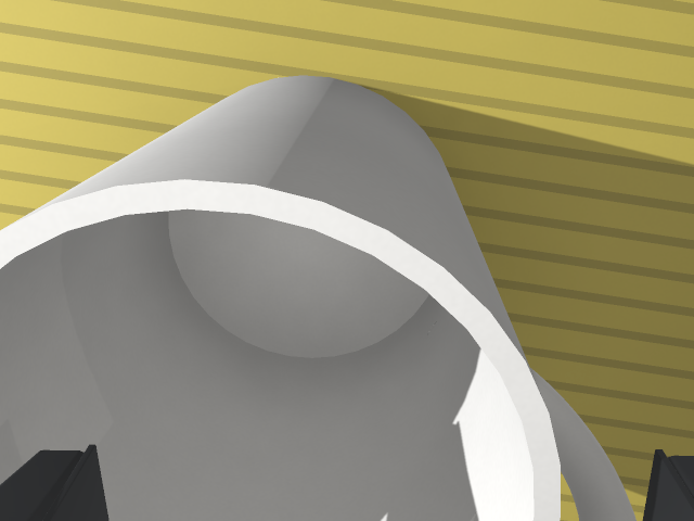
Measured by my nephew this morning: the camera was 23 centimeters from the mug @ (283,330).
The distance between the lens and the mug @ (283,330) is 23 centimeters.
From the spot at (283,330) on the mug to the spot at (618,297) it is 11 centimeters.
